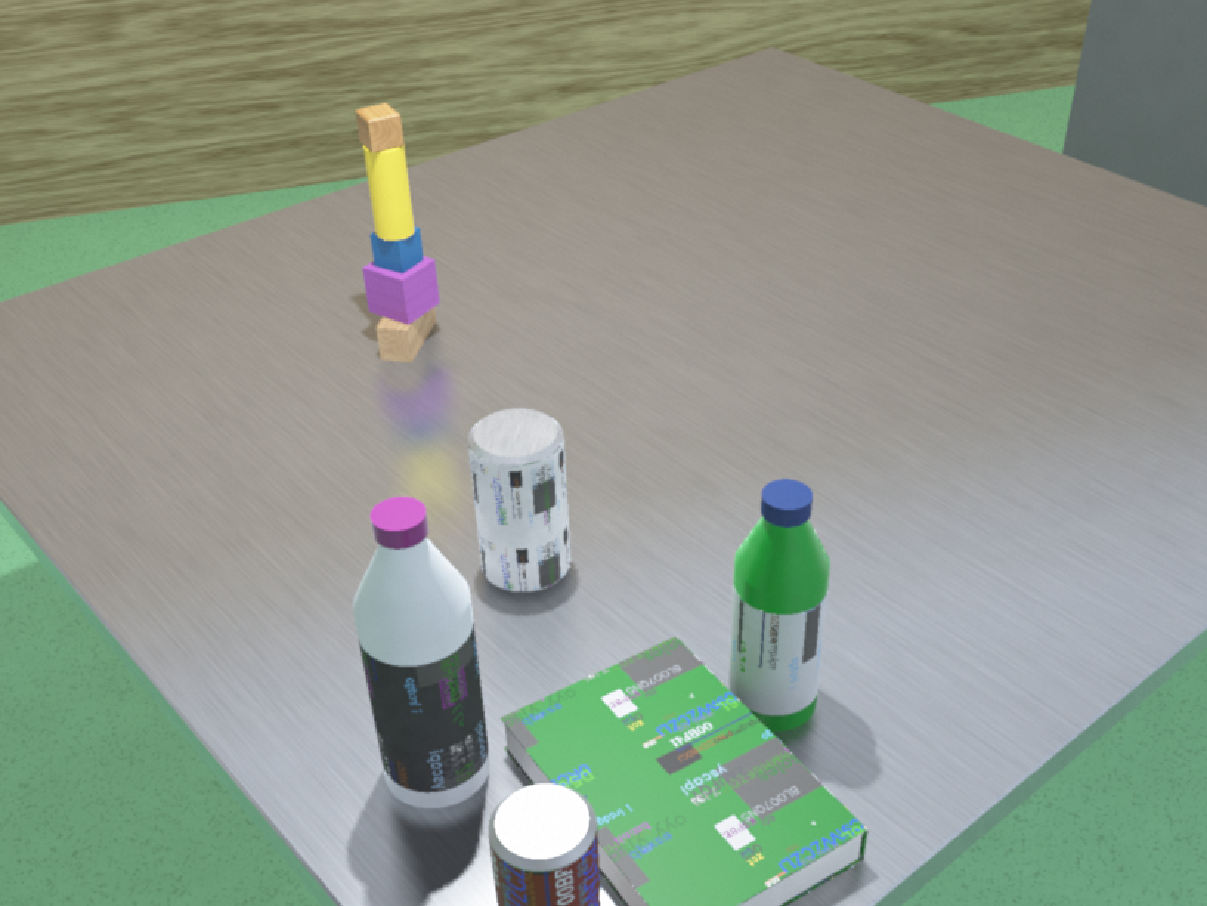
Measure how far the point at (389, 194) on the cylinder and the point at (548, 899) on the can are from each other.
approx. 70.6 cm
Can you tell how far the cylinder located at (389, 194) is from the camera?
approx. 115.9 cm
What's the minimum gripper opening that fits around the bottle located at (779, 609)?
approx. 5.6 cm
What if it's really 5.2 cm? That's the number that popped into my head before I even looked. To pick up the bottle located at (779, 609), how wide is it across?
approx. 5.6 cm
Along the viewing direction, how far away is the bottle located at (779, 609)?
approx. 82 cm
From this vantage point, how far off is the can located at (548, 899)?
approx. 65.7 cm
